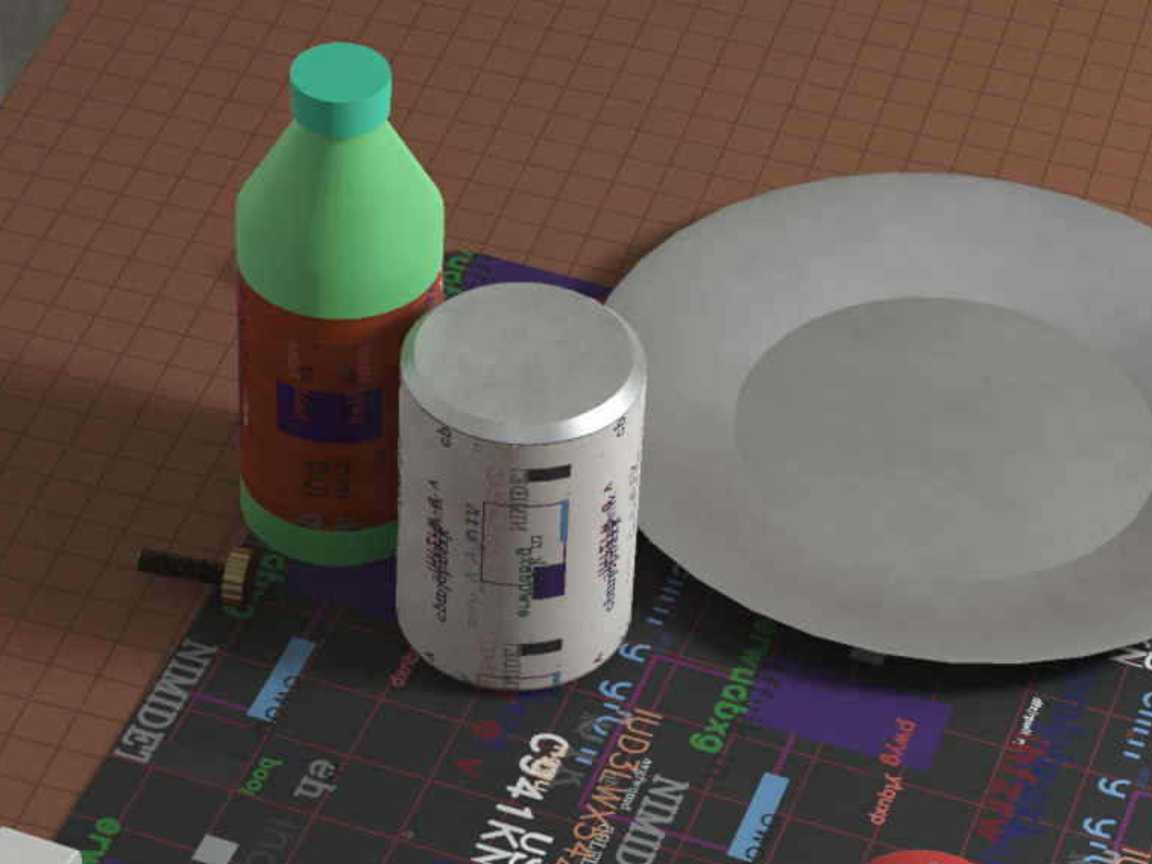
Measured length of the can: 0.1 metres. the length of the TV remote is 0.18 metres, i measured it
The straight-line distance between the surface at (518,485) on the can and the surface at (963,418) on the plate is 0.17 metres.
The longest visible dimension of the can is 0.1 metres.
